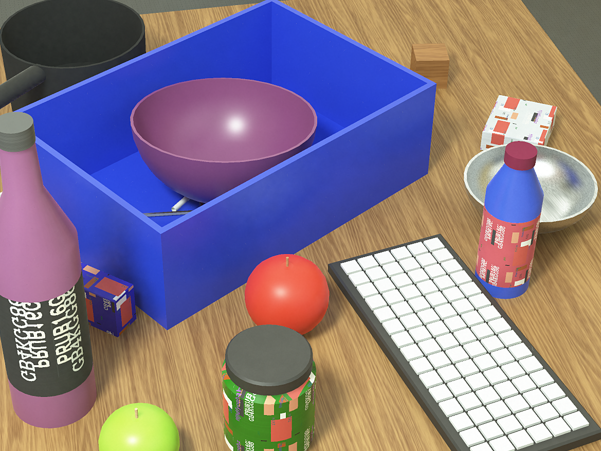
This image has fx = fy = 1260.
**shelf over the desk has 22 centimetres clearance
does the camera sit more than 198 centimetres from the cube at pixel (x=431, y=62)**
no

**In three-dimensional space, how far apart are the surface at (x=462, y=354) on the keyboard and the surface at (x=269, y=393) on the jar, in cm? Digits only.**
23

